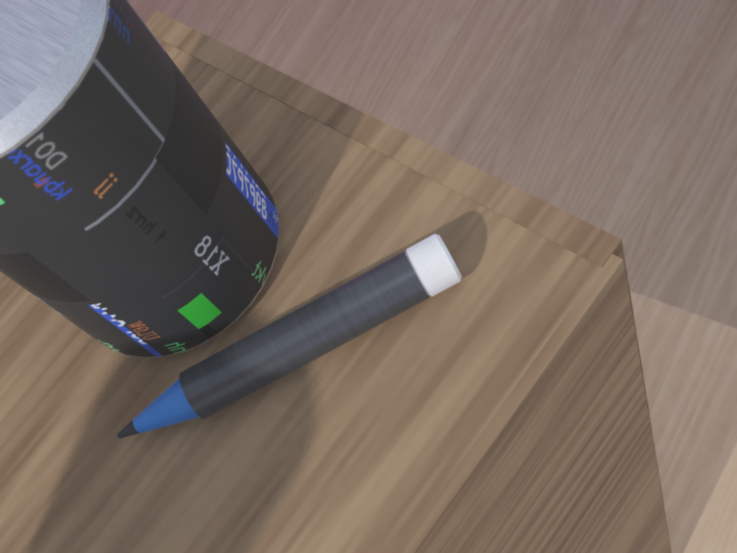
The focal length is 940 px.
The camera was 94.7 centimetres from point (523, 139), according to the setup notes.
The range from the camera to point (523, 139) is 94.7 centimetres.
